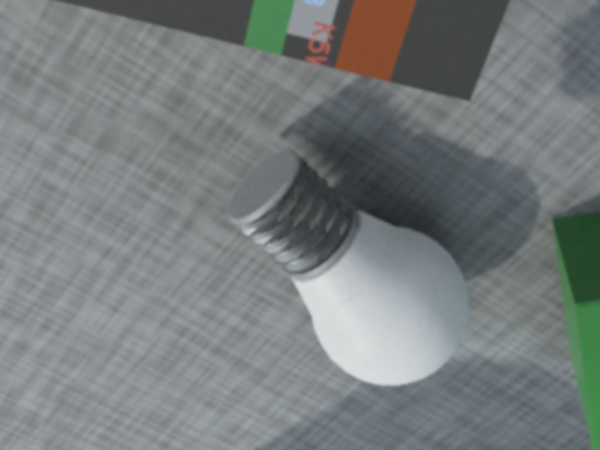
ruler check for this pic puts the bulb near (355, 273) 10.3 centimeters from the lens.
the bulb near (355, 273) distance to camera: 10.3 centimeters
